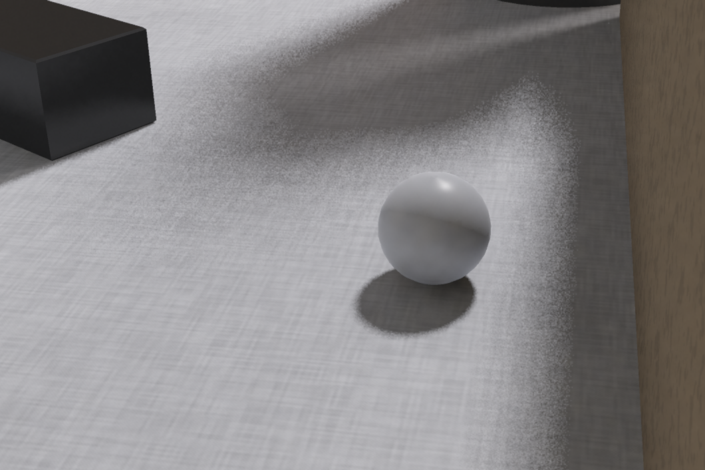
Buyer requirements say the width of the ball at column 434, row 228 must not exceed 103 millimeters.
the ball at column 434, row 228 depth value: 239 millimeters
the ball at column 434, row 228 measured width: 25 millimeters
